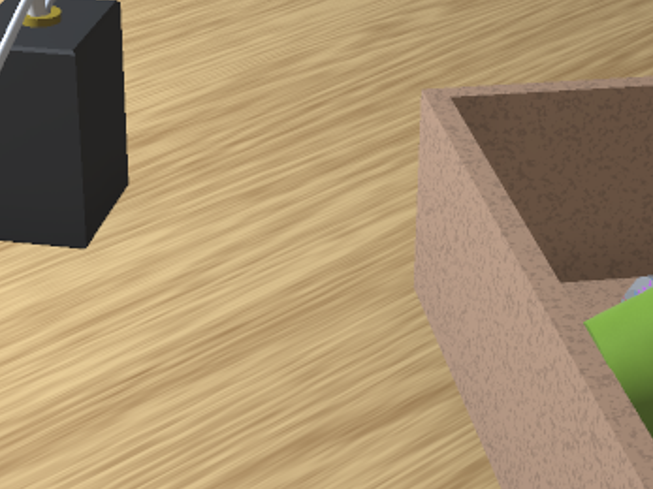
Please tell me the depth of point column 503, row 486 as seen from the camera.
79.2 cm

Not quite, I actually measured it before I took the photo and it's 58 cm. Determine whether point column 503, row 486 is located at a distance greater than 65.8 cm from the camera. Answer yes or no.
no

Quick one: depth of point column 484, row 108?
66.4 cm

